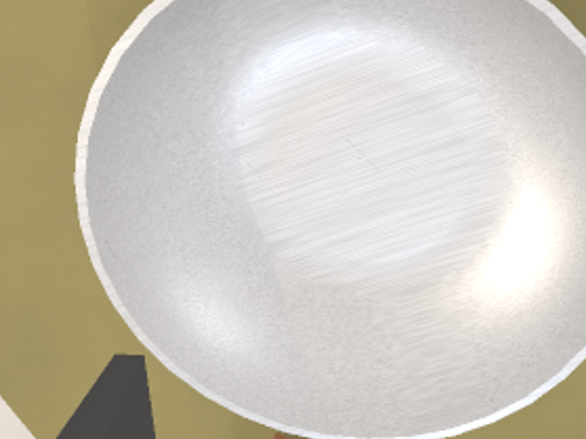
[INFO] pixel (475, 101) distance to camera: 25.2 centimetres
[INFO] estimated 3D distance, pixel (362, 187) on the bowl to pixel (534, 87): 6.7 centimetres
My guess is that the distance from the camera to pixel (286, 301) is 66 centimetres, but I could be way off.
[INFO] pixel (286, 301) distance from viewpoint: 29.2 centimetres
